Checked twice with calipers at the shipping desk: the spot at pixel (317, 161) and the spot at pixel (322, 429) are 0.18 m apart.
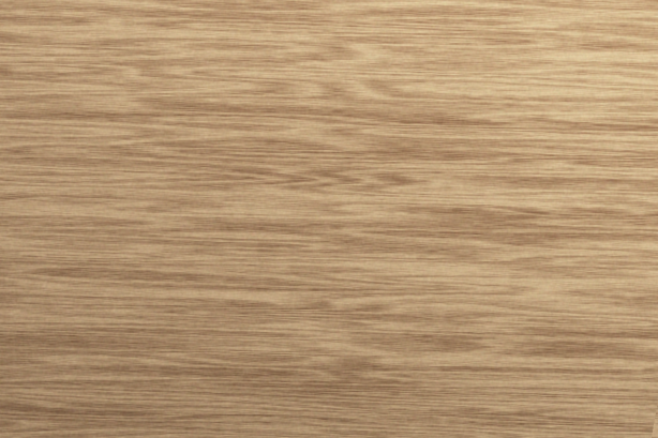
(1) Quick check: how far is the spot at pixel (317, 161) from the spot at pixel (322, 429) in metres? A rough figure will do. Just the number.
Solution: 0.18
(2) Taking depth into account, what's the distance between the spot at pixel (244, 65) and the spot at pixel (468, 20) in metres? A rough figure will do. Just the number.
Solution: 0.1
